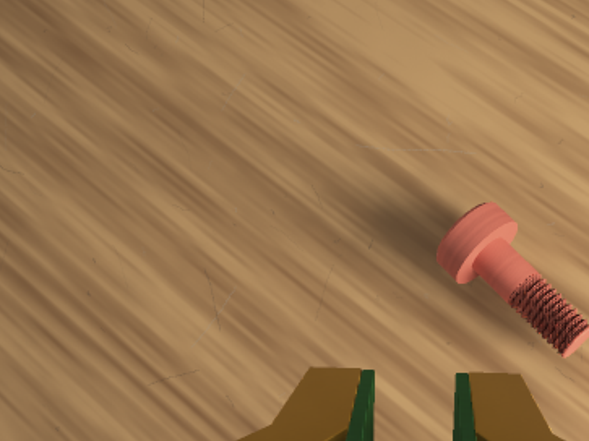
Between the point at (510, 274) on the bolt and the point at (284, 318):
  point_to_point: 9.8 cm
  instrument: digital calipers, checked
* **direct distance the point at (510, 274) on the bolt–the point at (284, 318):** 9.8 cm.
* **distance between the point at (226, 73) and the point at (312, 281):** 11.1 cm.
